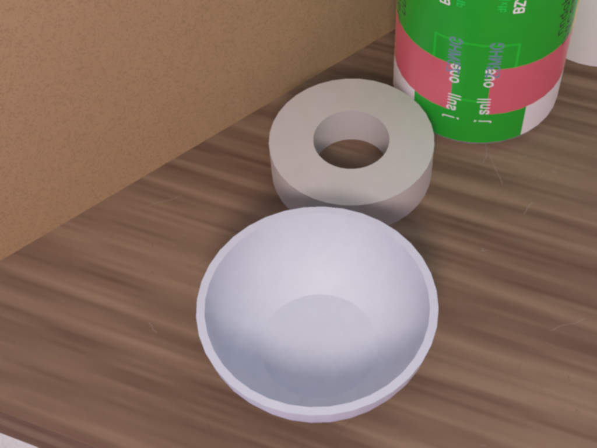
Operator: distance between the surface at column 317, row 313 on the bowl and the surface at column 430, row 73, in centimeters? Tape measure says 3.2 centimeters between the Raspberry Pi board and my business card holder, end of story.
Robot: 11
